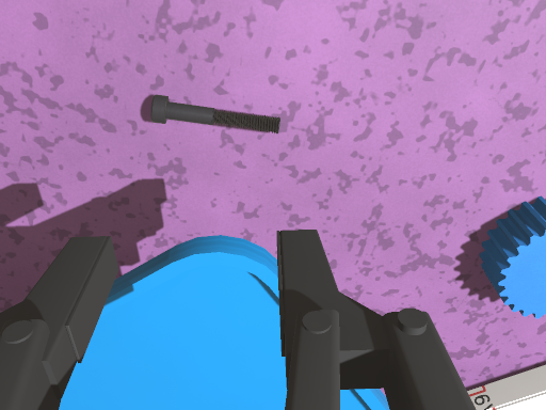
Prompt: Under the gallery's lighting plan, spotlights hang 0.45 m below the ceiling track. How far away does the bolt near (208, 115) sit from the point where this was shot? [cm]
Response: 16.1 cm

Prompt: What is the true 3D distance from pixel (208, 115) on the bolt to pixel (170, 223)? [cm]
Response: 5.2 cm

